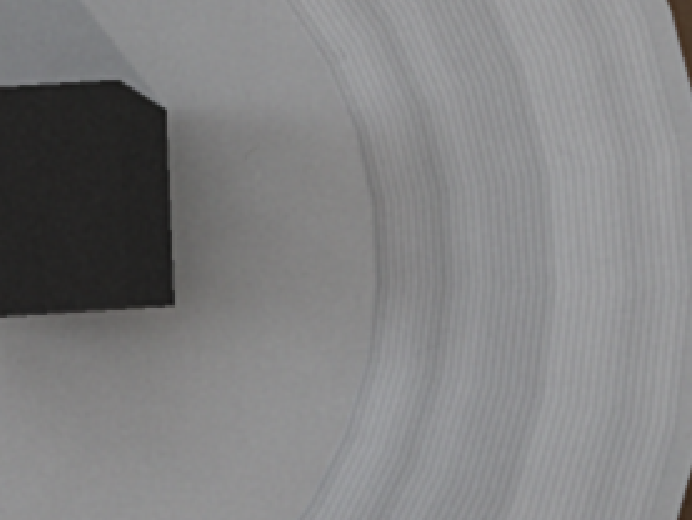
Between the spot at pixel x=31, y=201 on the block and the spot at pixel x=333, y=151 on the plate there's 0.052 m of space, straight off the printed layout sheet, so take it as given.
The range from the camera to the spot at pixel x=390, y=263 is 0.252 m.
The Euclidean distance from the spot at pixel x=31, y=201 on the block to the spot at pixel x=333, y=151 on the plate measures 0.052 m.
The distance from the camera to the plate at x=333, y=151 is 0.255 m.
